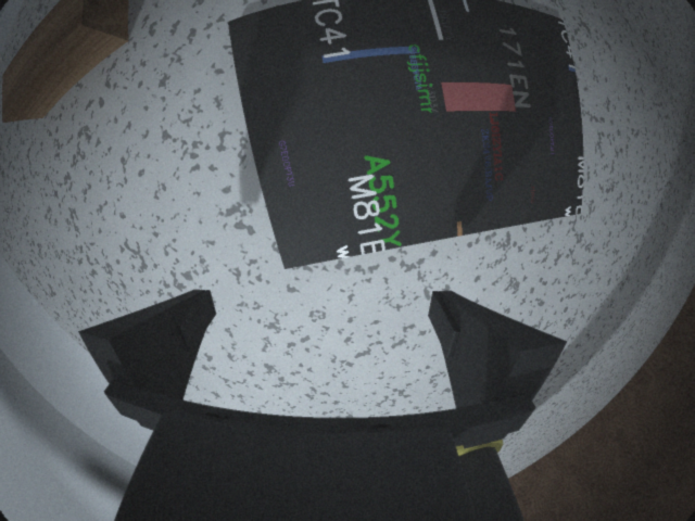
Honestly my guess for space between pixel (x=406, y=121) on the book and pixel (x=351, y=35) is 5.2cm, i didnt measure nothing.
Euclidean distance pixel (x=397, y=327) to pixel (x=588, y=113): 18.3cm
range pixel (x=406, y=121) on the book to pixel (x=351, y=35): 4.3cm
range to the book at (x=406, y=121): 9.5cm
